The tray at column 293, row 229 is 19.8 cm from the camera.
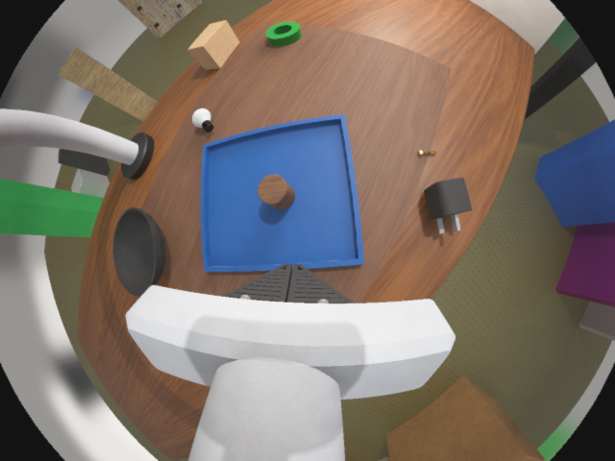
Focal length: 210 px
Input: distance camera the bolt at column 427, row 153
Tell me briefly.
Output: It's 17.7 cm away.
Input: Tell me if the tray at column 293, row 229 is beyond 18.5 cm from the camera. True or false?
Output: true
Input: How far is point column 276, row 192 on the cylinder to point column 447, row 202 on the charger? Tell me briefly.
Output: It comes to 14.3 cm.
